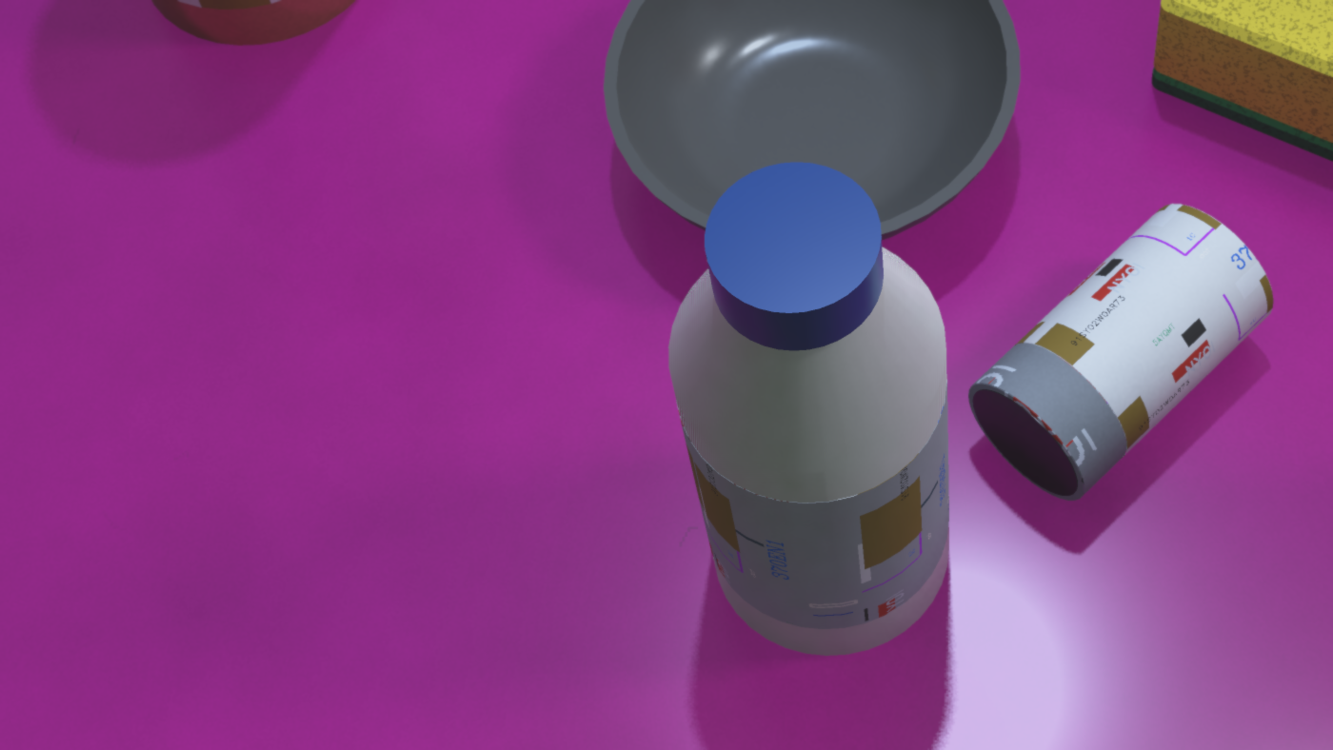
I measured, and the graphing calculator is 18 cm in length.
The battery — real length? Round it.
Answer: roughly 7 cm
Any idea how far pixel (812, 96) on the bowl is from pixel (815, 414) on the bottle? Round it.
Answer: roughly 17 cm
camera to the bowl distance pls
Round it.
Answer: roughly 56 cm
